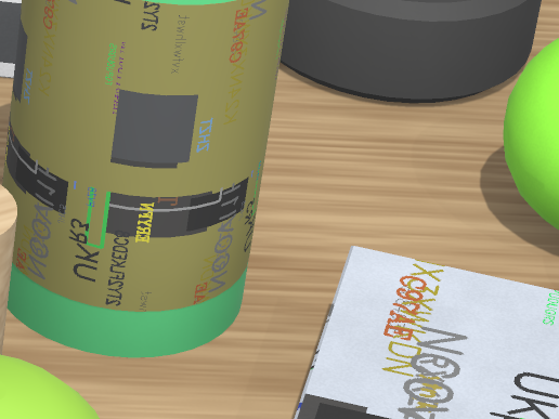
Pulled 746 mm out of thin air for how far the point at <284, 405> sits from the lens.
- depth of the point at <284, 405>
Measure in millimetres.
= 901
